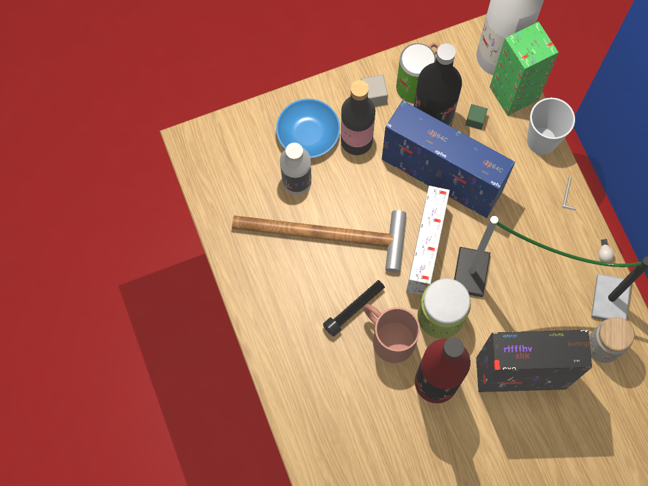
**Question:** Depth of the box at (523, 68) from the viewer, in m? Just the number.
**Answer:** 1.93

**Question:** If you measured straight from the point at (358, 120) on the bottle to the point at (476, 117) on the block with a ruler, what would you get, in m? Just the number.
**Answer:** 0.26

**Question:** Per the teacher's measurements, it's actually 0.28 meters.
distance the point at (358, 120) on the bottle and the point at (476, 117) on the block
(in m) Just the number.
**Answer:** 0.28

